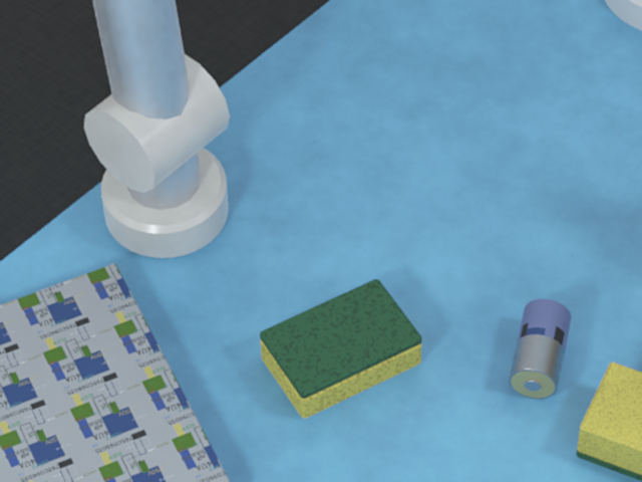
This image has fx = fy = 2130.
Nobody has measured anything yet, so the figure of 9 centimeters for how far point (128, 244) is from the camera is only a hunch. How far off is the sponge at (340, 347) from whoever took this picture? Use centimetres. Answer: 143
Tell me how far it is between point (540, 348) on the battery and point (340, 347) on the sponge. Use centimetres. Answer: 13
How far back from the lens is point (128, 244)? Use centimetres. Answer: 152
